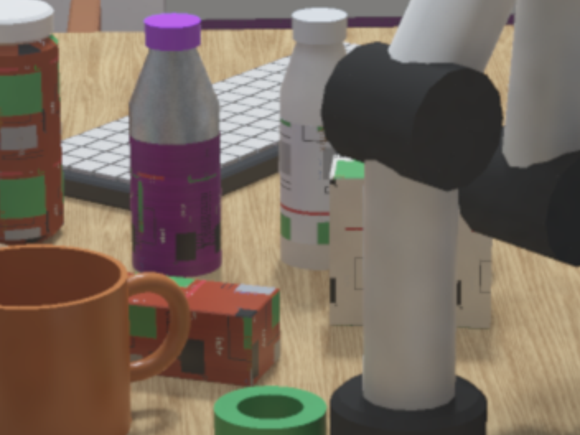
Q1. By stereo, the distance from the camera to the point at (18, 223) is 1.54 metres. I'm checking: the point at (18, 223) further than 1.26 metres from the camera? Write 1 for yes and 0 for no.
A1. 1

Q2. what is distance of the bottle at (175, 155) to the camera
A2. 1.43 metres from the camera.

